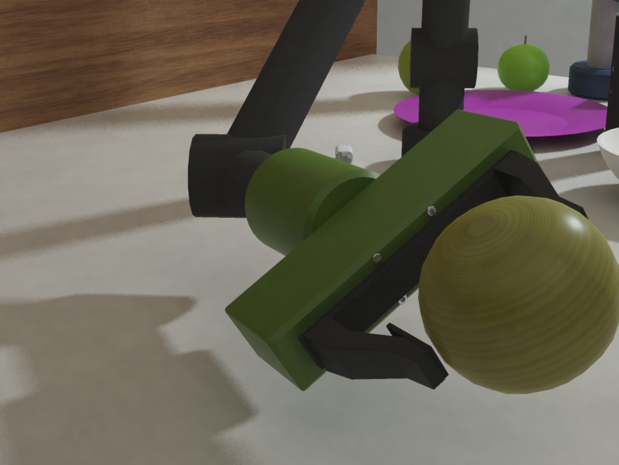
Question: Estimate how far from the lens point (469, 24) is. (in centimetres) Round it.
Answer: 422 centimetres.

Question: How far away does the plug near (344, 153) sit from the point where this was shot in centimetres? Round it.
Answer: 90 centimetres.

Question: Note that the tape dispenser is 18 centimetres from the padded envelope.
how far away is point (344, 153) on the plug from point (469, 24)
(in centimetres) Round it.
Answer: 348 centimetres.

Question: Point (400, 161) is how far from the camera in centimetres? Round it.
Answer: 49 centimetres.

